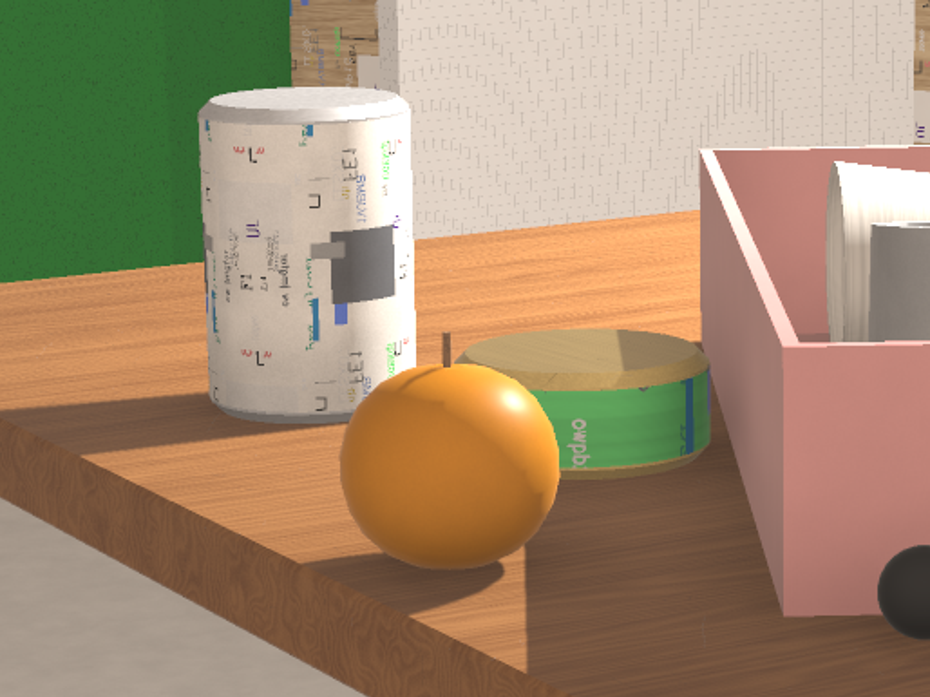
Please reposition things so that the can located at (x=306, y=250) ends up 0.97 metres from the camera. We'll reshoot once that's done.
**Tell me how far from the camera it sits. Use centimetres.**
115.8 centimetres

